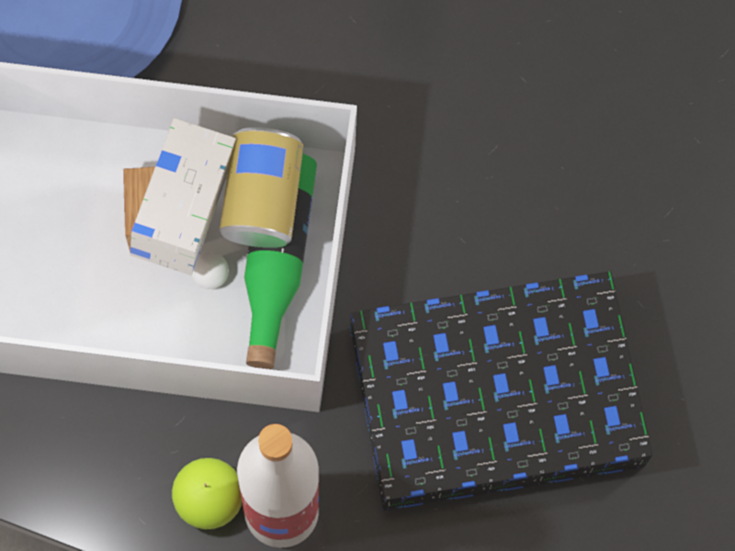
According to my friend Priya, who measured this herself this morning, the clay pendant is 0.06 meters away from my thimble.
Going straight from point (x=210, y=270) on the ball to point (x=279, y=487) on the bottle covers 0.33 meters.
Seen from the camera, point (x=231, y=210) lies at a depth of 1.97 meters.
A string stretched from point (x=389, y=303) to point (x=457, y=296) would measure 0.09 meters.
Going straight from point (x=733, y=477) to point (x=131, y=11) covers 0.84 meters.
